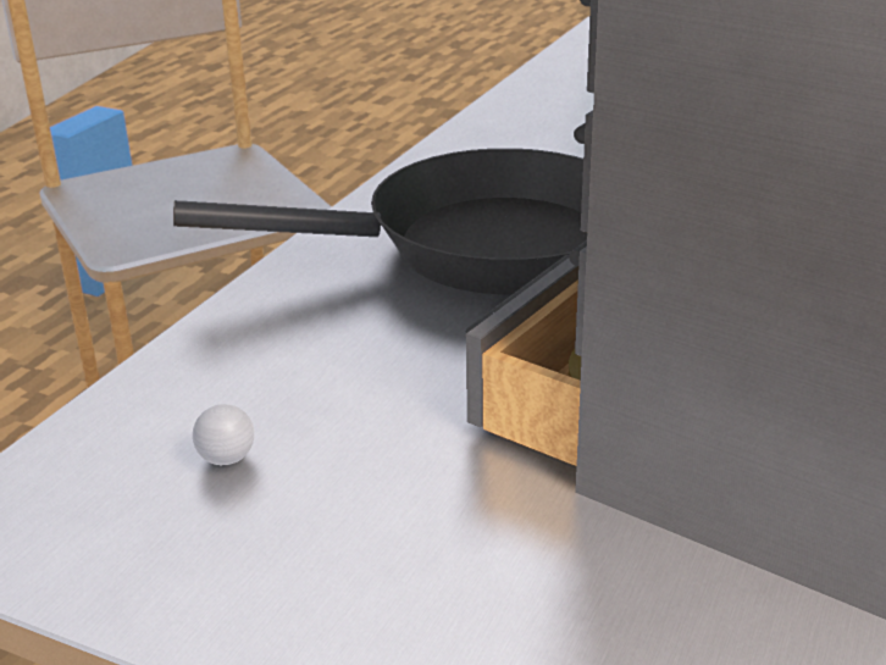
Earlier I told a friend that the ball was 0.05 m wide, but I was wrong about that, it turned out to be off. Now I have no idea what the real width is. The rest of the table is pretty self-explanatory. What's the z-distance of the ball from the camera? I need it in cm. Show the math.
Actual size ≈ 3.8 cm
Edge pixels: (195, 448), (250, 421)
Apparent size = √((250 - 195)² + (448 - 421)²) = 61 px
Focal length ≈ 1150 px
Distance = focal length × actual size / apparent size = 1150 × 3.8 / 61 = 71.6 cm
